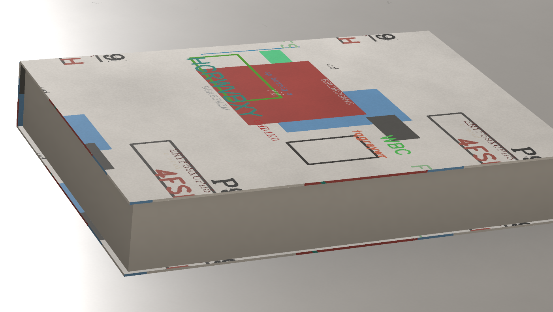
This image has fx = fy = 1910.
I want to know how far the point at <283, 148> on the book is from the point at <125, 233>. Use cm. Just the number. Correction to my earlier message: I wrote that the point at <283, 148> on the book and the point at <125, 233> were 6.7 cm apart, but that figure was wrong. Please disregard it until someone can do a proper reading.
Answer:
7.7
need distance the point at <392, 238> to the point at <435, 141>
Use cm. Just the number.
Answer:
4.5
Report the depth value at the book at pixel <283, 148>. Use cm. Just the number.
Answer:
73.2
